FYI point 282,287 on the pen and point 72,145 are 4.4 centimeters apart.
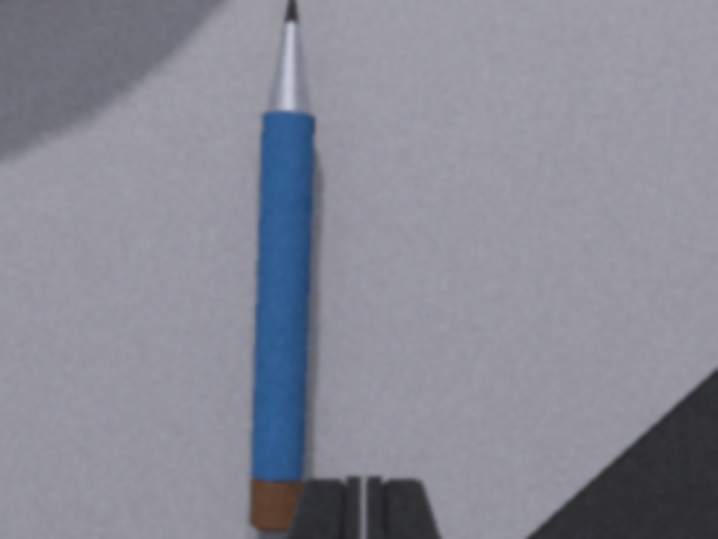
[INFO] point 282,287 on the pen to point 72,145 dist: 4.4 centimeters
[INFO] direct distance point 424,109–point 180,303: 5.1 centimeters
